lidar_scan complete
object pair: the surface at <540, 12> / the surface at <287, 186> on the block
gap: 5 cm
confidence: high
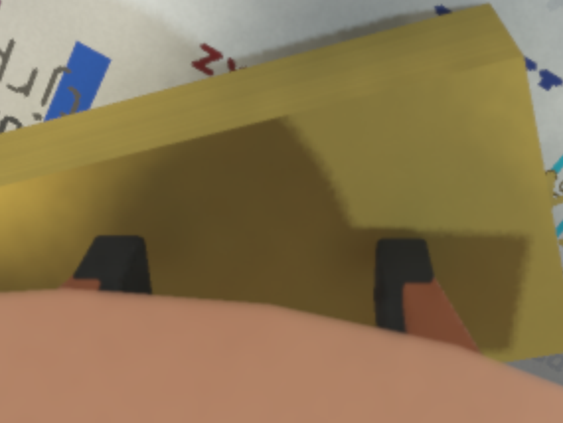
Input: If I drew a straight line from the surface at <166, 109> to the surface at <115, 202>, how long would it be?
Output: I get 1.8 cm.
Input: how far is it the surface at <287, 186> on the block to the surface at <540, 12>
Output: Straight line: 5 cm.
